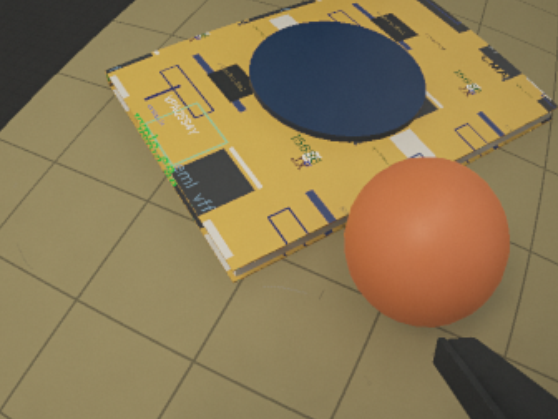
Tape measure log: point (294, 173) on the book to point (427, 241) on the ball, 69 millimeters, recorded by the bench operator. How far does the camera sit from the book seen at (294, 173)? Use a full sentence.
Along the camera's viewing axis, the book seen at (294, 173) is 193 millimeters out.

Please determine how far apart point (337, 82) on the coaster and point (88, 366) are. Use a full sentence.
The direct distance between point (337, 82) on the coaster and point (88, 366) works out to 143 millimeters.

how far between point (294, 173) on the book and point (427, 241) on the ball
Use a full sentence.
A straight line from point (294, 173) on the book to point (427, 241) on the ball would be 69 millimeters long.

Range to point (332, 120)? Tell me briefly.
The distance between the lens and point (332, 120) is 204 millimeters.

